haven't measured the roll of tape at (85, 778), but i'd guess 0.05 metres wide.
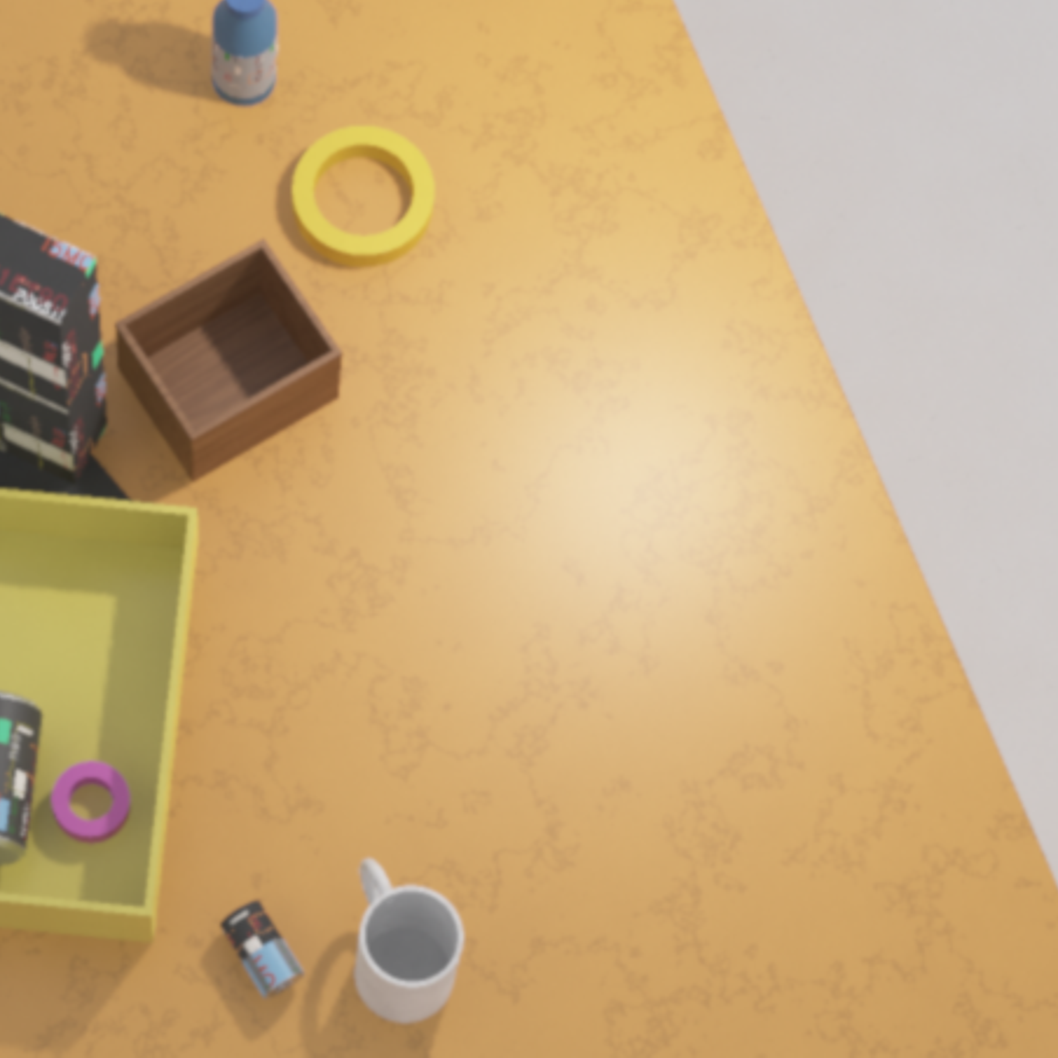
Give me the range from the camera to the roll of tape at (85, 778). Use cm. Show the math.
True span ≈ 5.5 cm
Opposite edges: (52, 801), (129, 801)
Apparent span = 129 - 52 = 77 px
Focal length ≈ 3910 px
Distance = focal length · true span / apparent span = 3910 · 5.5 / 77 = 279.3 cm
